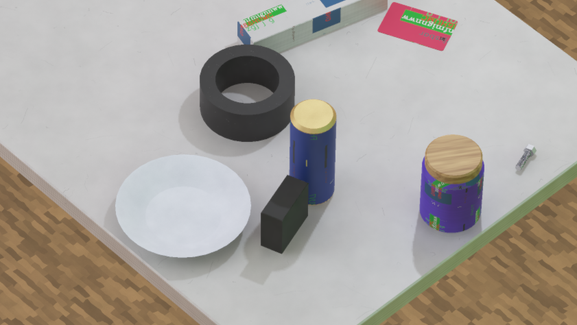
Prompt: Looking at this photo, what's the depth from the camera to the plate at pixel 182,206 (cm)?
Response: 433 centimetres

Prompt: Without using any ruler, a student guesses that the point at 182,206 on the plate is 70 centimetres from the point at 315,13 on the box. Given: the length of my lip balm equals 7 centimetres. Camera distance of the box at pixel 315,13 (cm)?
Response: 449 centimetres

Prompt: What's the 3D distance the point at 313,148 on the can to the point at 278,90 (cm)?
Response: 16 centimetres

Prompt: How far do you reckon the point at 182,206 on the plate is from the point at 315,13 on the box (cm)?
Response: 32 centimetres

